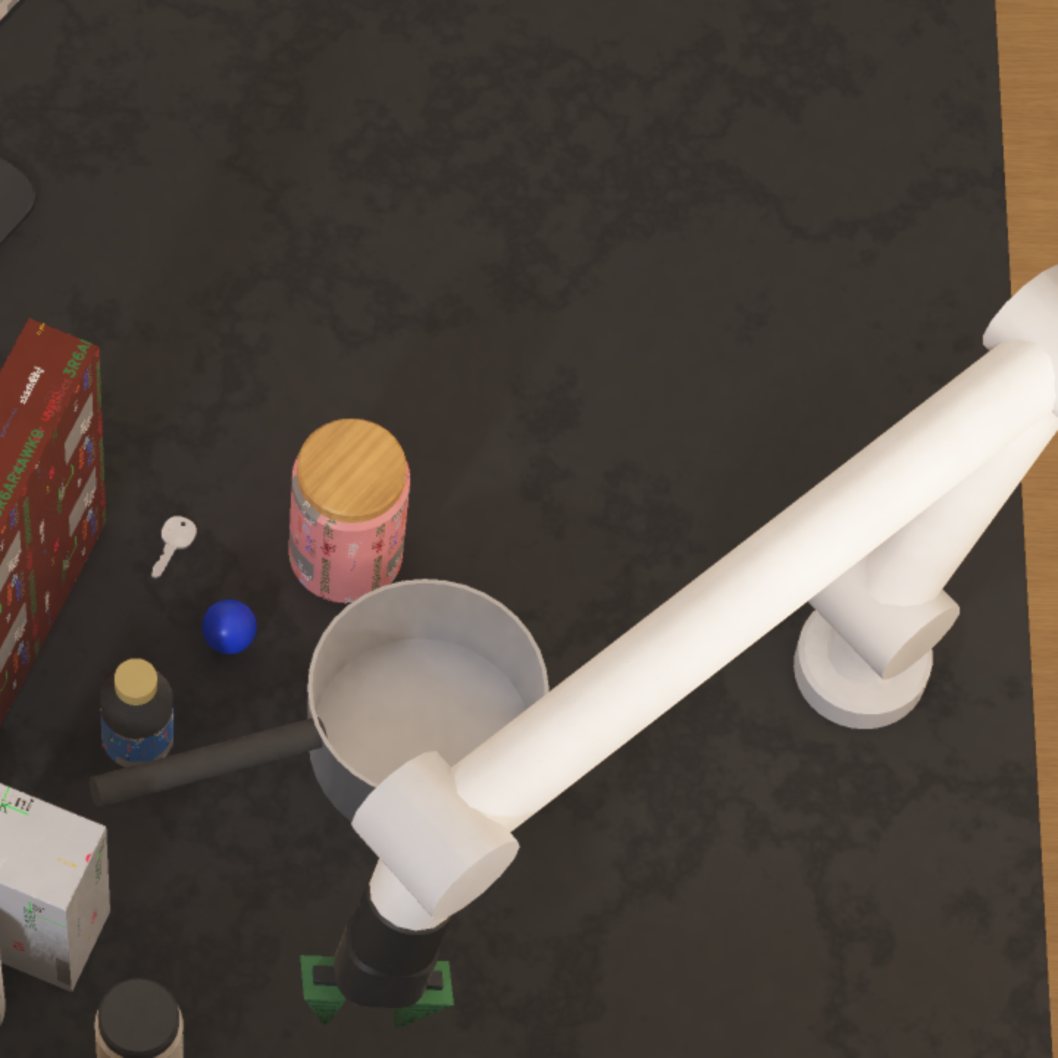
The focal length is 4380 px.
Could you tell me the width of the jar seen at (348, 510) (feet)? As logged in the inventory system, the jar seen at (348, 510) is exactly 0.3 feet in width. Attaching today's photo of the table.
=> 0.3
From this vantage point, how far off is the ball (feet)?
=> 11.7
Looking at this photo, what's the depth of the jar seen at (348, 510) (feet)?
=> 11.4
